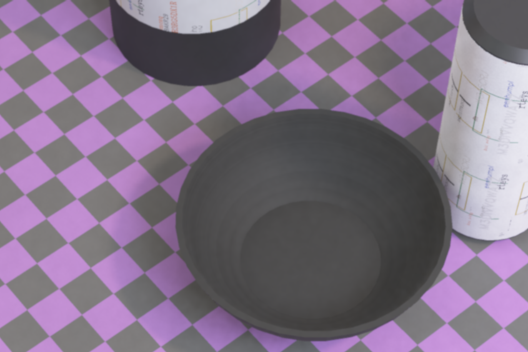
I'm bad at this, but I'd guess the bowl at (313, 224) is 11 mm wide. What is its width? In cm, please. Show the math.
Distance ≈ 65.4 cm
Opposite edges: (175, 225), (452, 225)
Size in the image = 452 − 175 = 277 px
Focal length ≈ 1480 px
Actual size = distance × size in the image / focal length = 65.4 × 277 / 1480 = 12.2 cm
